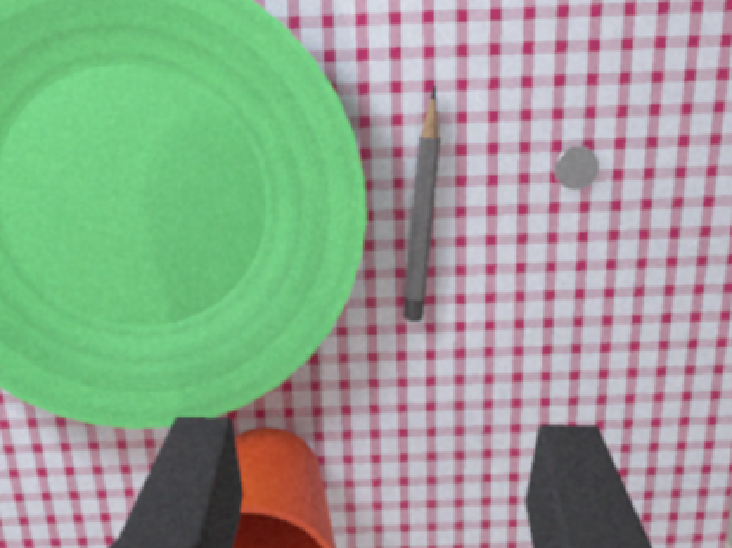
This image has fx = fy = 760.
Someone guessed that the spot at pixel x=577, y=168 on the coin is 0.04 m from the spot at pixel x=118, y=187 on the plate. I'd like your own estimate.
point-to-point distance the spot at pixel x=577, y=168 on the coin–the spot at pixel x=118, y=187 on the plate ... 0.22 m
